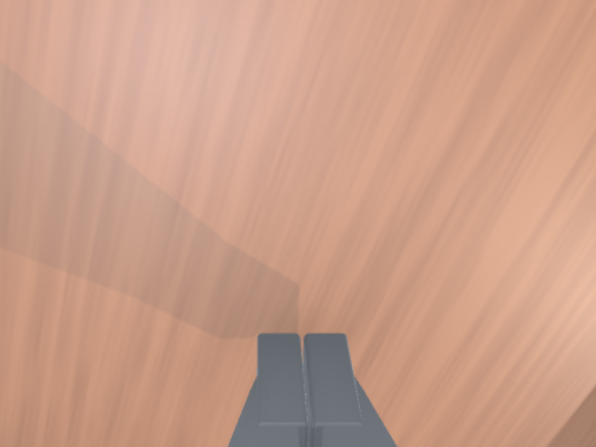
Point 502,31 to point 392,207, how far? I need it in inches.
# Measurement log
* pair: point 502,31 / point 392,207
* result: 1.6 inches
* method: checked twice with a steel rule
1.6 inches.
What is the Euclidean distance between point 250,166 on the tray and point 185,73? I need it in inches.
~0.9 inches.
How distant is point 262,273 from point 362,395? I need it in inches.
~1.4 inches.
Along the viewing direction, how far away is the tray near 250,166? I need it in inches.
~4.8 inches.
